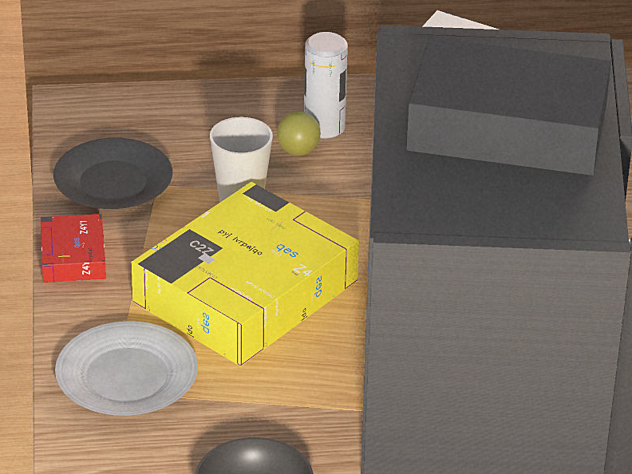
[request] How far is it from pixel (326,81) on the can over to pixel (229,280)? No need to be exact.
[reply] 38 cm.
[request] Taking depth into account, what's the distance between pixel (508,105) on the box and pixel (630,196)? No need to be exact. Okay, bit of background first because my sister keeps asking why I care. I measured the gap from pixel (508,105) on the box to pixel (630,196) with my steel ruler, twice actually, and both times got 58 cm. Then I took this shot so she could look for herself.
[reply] 58 cm.
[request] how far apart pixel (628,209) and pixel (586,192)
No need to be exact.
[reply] 54 cm.
